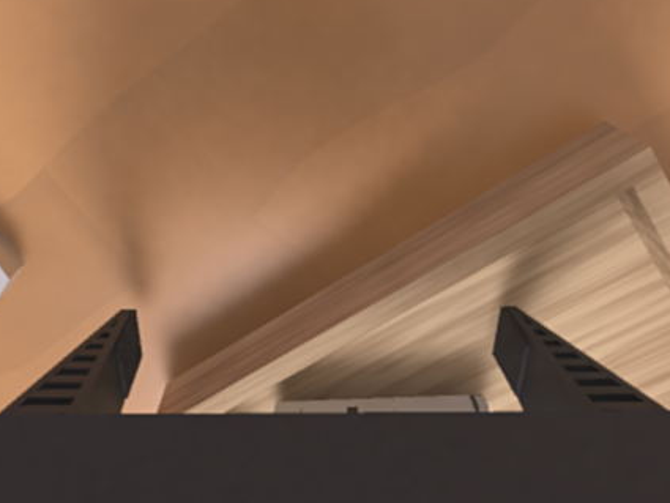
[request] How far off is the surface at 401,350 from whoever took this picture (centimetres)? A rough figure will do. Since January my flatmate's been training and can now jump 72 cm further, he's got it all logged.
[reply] 18 cm
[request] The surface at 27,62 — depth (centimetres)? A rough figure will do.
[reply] 13 cm
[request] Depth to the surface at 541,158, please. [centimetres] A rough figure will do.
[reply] 15 cm
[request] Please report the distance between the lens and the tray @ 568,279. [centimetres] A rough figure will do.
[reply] 17 cm
